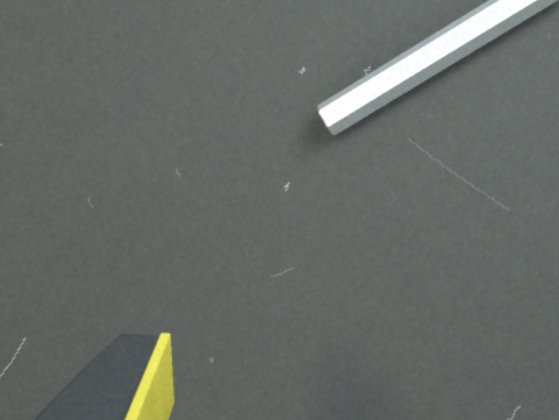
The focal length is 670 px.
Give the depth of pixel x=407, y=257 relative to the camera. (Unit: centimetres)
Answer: 16.8 cm.
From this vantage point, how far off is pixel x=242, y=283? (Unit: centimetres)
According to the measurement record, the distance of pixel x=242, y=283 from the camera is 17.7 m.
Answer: Roughly 17.7 cm. The 17.7 m figure must have the wrong number or unit.
